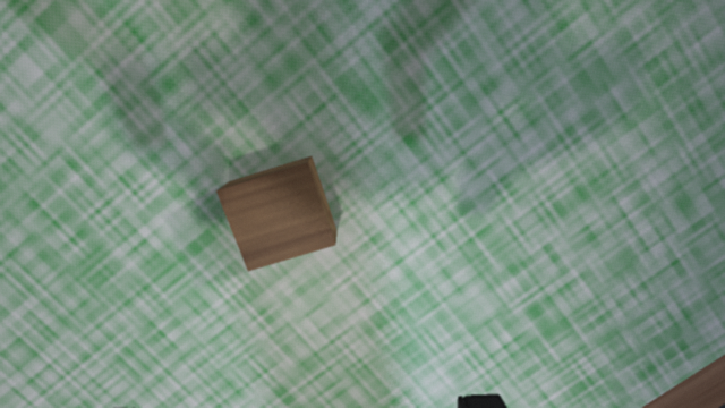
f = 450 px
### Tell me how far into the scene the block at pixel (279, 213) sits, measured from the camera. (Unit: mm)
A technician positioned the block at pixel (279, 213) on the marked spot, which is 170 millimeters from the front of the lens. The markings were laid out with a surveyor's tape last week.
170

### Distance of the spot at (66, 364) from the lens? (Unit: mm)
203

